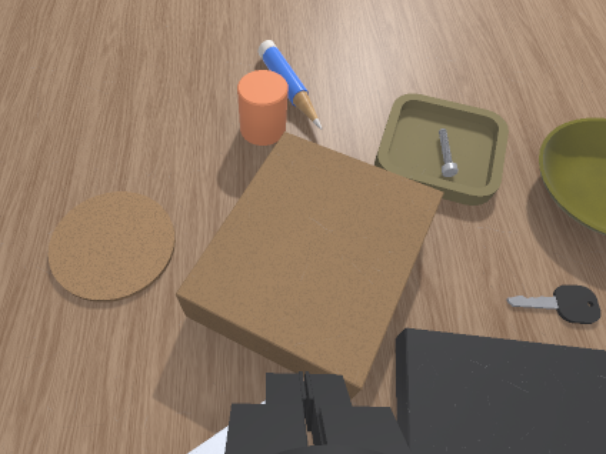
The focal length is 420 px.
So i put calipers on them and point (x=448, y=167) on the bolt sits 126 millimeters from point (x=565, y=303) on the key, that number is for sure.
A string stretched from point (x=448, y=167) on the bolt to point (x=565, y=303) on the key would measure 126 millimeters.
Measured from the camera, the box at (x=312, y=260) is 262 millimeters away.
